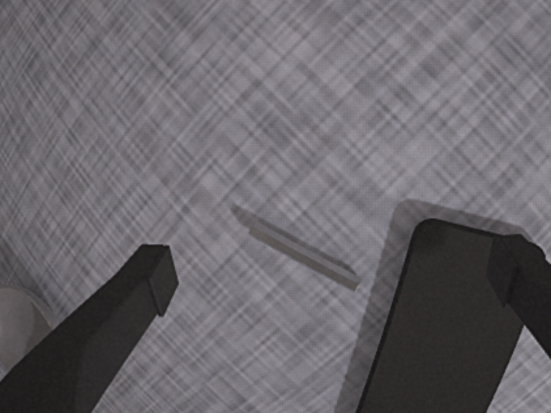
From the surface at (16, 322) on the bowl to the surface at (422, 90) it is 340 millimetres.
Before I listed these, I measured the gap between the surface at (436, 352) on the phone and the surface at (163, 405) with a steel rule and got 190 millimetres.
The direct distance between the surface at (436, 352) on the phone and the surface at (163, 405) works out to 190 millimetres.
